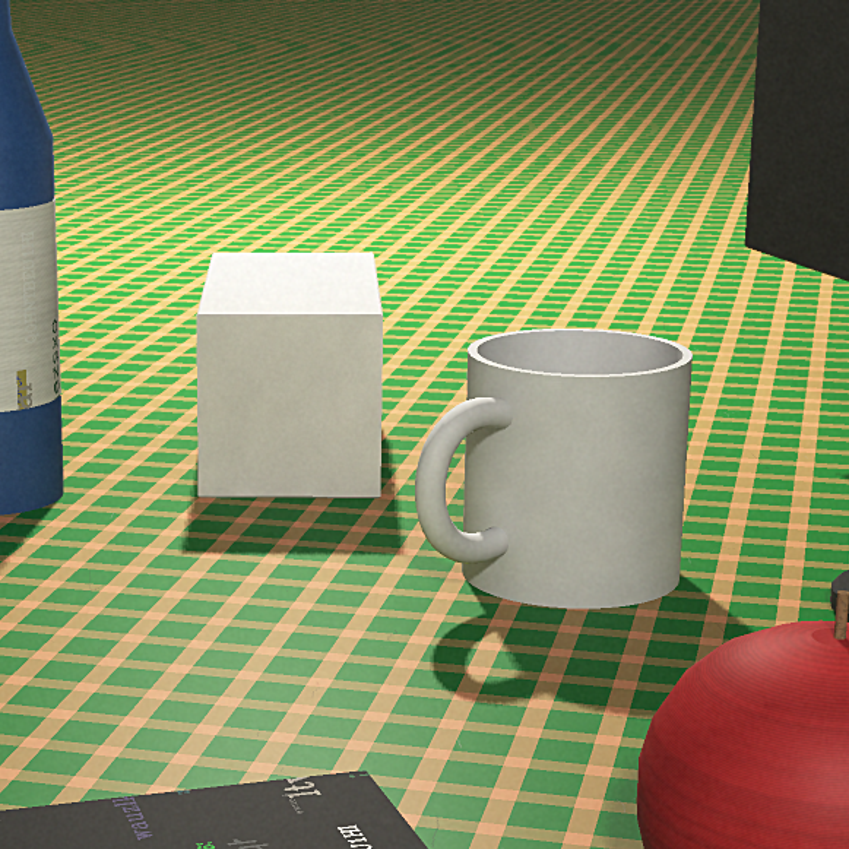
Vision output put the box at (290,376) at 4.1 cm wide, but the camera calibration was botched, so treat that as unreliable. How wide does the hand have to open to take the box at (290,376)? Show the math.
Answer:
Depth ≈ 81.9 cm
Edges: (198, 375), (382, 375)
Size in pixels = 382 - 198 = 184 px
Focal length ≈ 2160 px
Physical size = depth * size in pixels / focal length = 81.9 * 184 / 2160 = 7.0 cm
